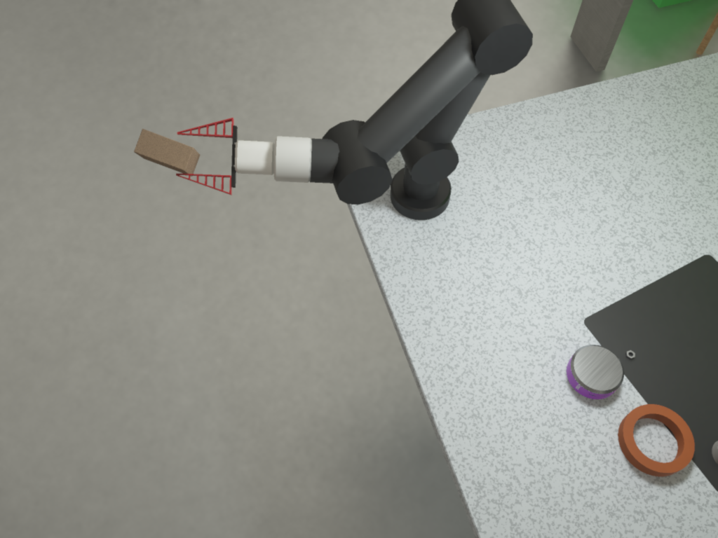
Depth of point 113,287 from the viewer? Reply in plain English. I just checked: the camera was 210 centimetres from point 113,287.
The distance from the camera to point 113,287 is 210 centimetres.
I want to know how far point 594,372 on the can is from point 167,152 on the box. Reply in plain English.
The direct distance between point 594,372 on the can and point 167,152 on the box works out to 74.5 centimetres.
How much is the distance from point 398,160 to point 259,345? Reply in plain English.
From point 398,160 to point 259,345 it is 92.3 centimetres.
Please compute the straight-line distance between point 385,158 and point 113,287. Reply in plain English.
Between point 385,158 and point 113,287, the distance is 144.1 centimetres.
